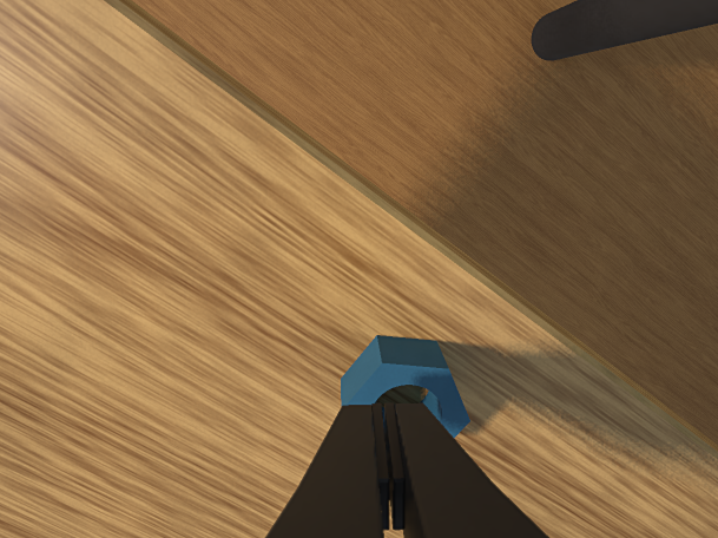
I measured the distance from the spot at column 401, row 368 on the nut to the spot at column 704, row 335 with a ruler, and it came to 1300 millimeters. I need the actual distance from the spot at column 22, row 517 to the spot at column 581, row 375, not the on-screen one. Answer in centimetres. 18 centimeters
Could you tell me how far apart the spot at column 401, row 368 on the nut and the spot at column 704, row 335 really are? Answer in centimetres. 130 centimeters
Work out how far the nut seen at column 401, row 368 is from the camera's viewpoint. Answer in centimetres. 12 centimeters
